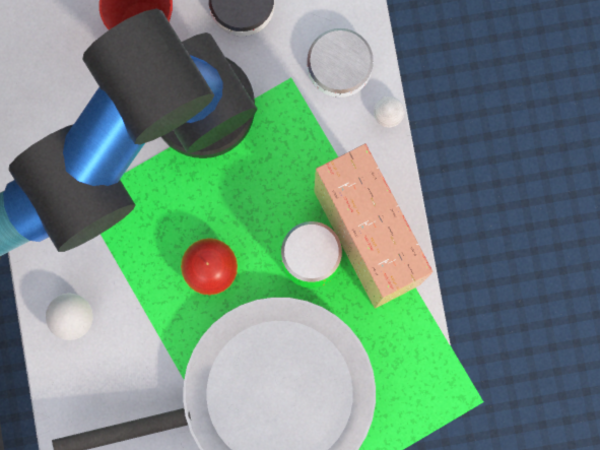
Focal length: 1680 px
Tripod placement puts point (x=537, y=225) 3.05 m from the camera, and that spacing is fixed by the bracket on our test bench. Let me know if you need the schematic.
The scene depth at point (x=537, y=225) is 3.05 m.
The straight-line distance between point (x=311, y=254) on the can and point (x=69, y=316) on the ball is 0.31 m.
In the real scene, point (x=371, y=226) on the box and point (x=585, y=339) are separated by 1.18 m, point to point.
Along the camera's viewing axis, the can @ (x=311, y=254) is 2.05 m out.
